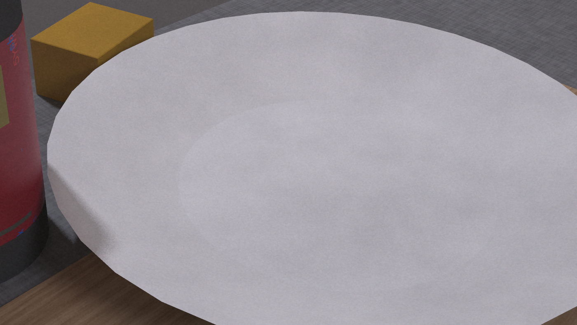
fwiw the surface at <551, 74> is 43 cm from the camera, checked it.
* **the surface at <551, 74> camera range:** 43 cm
